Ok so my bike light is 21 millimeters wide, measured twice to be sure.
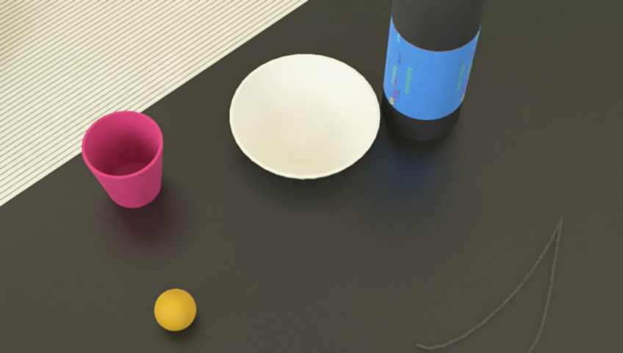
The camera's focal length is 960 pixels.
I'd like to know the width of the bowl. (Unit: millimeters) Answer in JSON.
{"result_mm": 159}
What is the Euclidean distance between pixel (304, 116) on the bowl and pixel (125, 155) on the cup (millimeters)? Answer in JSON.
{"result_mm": 199}
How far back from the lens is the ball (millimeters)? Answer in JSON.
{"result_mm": 904}
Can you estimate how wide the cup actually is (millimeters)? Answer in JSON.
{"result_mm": 77}
